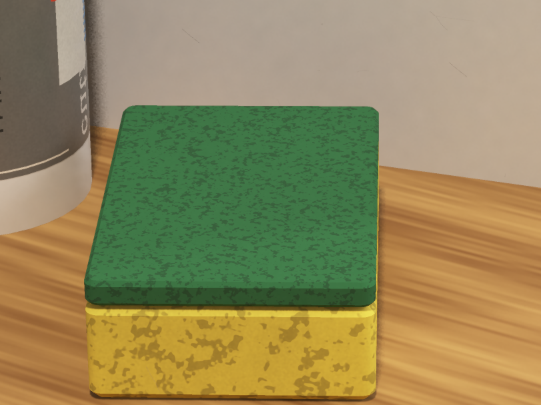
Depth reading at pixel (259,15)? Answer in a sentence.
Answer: It's about 0.707 m away.
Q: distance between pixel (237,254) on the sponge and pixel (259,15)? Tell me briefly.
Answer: ~0.122 m
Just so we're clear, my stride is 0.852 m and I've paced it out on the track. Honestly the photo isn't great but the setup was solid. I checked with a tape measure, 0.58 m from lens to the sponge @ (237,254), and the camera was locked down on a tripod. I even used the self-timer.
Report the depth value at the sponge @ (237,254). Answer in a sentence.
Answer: It's 0.58 m away.
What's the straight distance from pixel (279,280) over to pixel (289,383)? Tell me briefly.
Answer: 0.024 m
